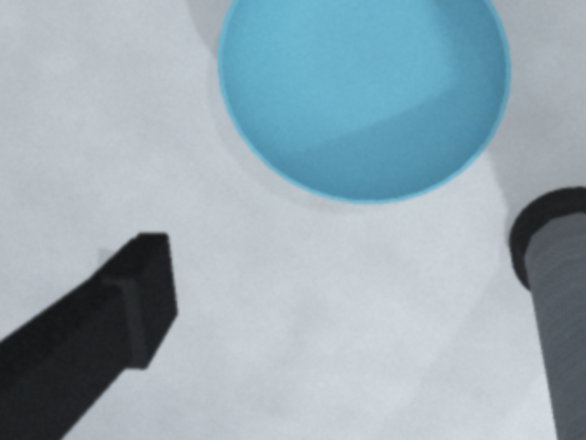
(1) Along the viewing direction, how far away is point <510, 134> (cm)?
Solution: 45.2
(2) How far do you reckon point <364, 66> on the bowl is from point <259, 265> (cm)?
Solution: 18.2
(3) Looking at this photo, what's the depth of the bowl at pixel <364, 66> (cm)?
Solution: 44
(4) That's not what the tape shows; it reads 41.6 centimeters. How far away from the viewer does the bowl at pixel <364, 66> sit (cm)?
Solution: 41.6
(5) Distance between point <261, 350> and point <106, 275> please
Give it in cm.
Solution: 43.7
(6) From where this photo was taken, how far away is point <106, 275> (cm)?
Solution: 13.5
